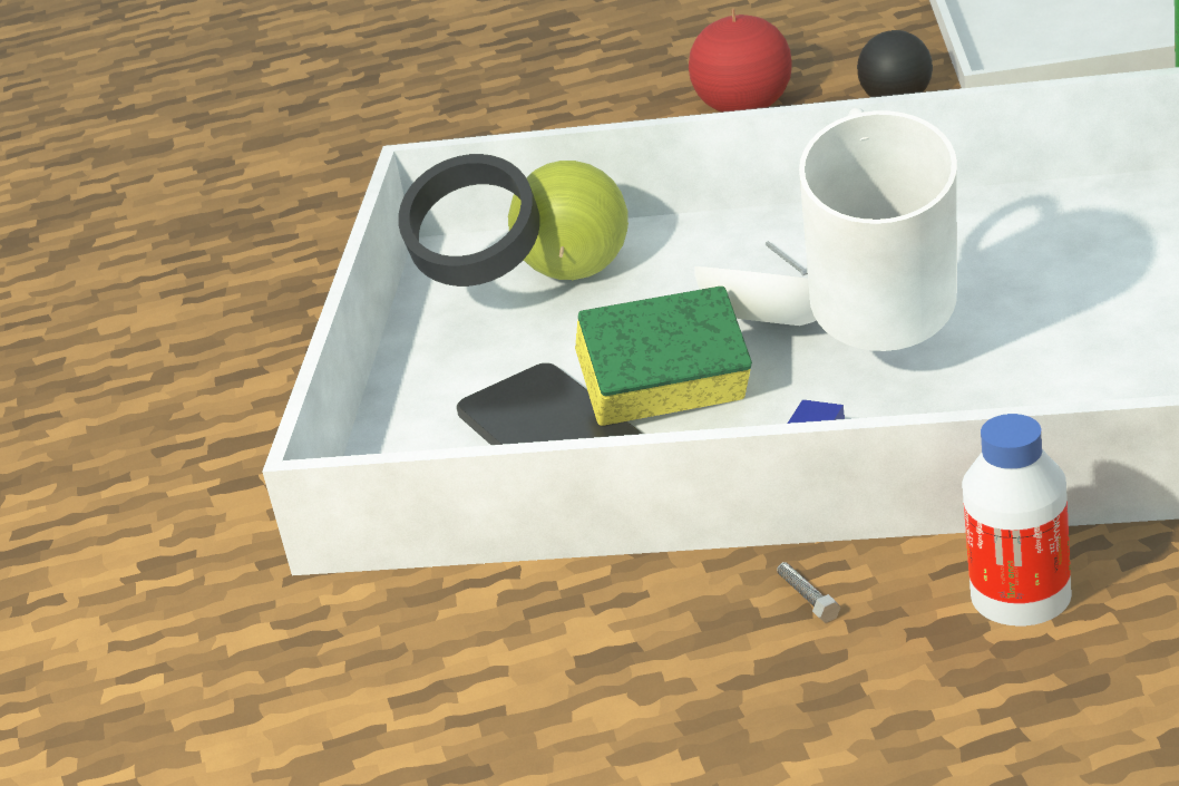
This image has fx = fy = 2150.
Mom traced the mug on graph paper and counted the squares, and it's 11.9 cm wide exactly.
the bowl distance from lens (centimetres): 183.3
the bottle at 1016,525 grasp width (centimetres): 7
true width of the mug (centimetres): 11.9
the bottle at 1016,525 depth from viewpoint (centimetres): 149.1
